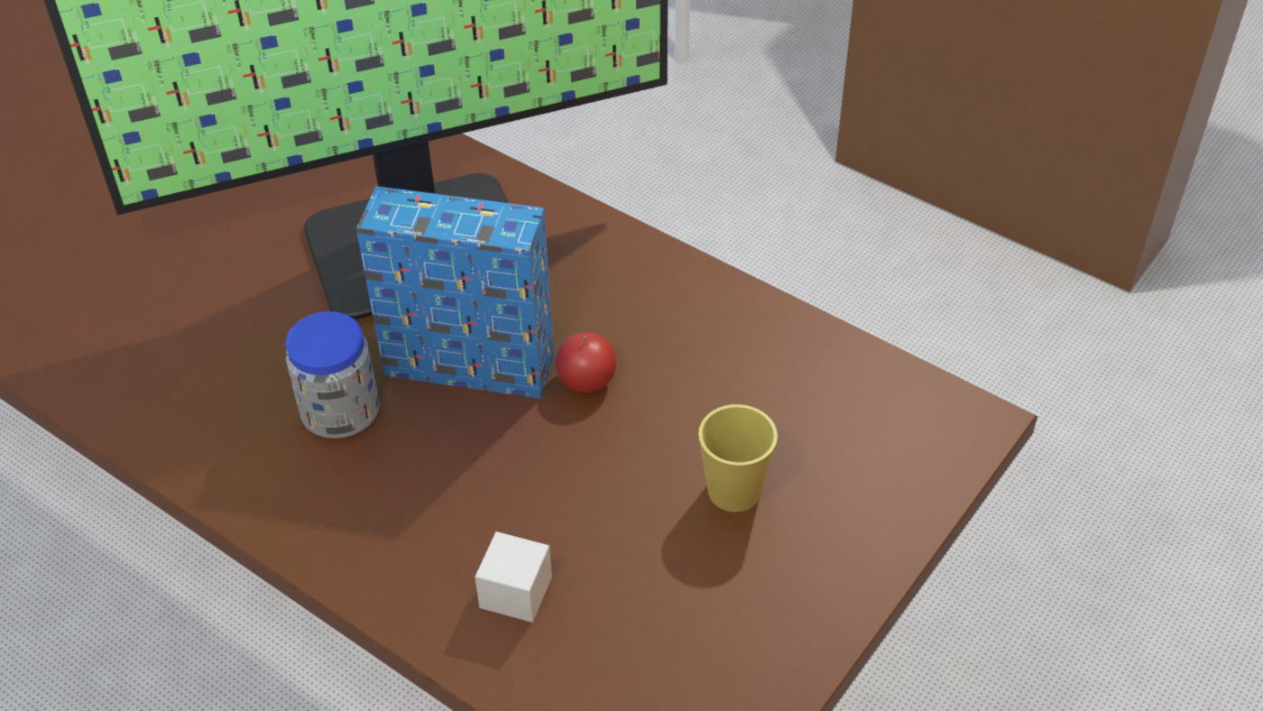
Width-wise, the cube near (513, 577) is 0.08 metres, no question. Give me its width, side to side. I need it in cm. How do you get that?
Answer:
Actual span = 8.0 cm (your figure)
So the width is 8.0 cm.
